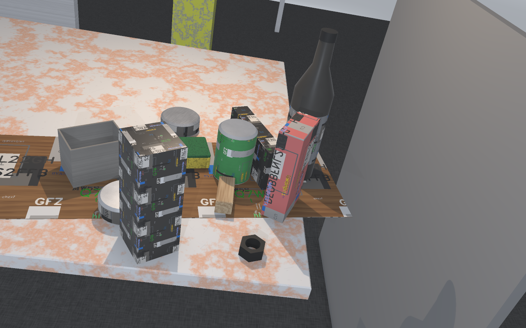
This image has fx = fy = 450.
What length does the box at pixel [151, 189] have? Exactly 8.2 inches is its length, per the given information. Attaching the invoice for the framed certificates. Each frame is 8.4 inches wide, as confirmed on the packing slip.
8.2 inches.
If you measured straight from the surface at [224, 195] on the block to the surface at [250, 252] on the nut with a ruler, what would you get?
5.3 inches.
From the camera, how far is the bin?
30.5 inches.
